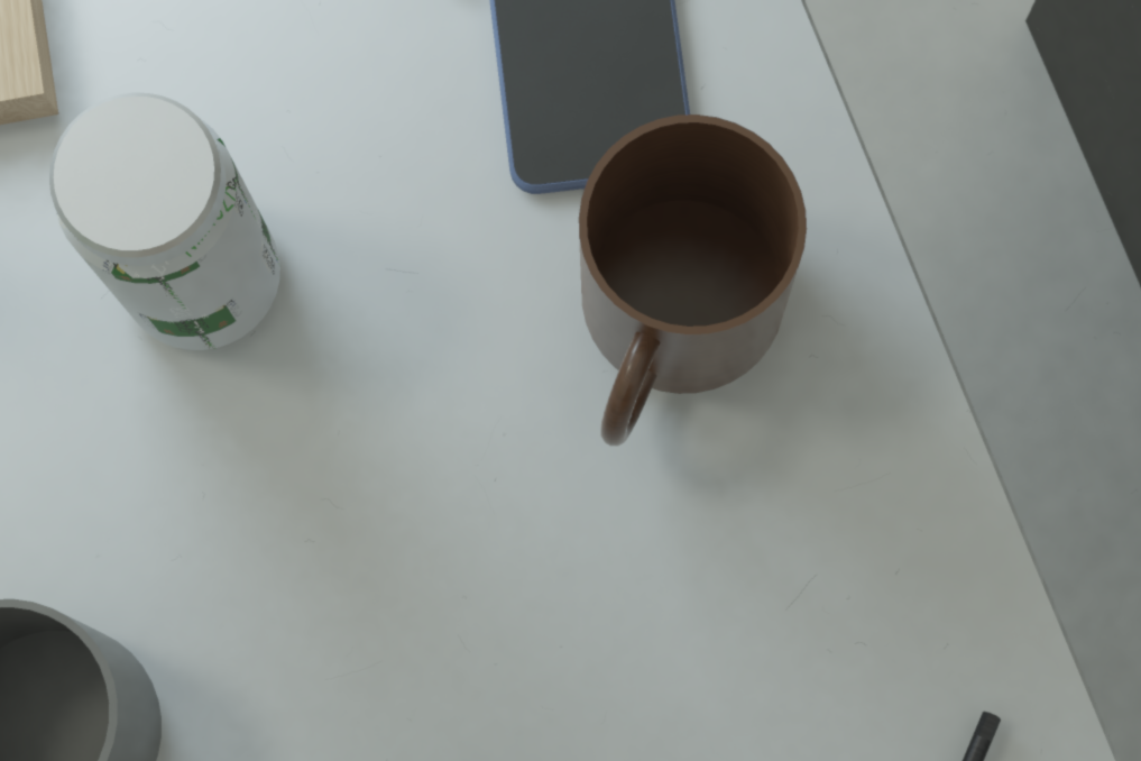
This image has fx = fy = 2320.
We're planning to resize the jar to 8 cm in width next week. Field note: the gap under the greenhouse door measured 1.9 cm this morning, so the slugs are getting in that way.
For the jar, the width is 6 cm.
